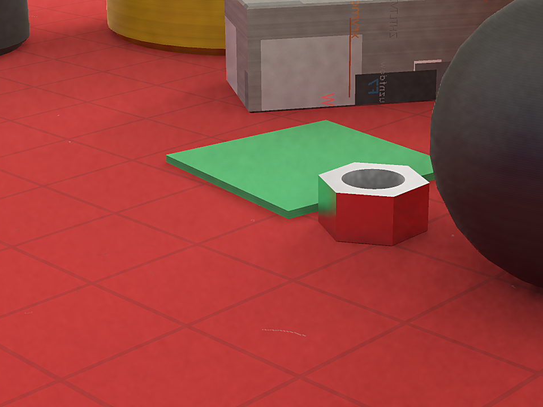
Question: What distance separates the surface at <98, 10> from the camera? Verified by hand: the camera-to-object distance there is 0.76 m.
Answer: The camera is 0.76 m from the surface at <98, 10>.

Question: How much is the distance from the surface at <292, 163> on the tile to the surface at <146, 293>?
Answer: 0.119 m

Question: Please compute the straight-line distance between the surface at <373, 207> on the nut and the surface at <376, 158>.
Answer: I get 0.082 m.

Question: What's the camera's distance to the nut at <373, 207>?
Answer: 0.371 m.

